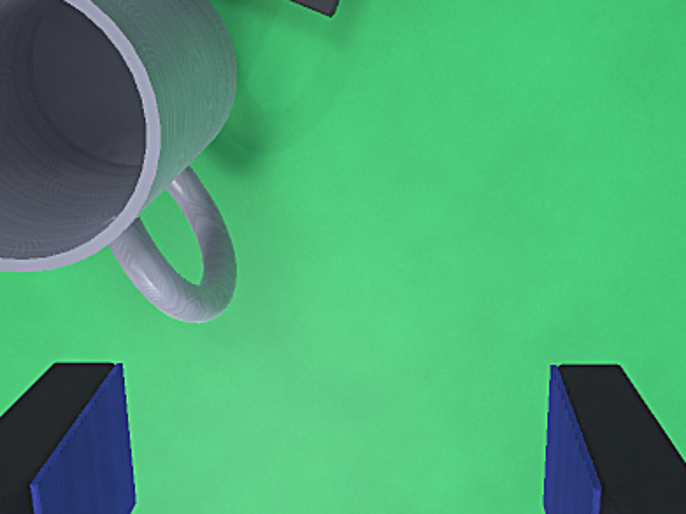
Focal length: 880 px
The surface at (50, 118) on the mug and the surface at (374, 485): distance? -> 17.3 centimeters
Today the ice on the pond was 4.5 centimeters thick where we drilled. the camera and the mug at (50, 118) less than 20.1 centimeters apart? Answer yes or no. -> No
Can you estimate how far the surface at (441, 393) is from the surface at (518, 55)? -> 12.3 centimeters
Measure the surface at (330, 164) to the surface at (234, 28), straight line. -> 5.3 centimeters
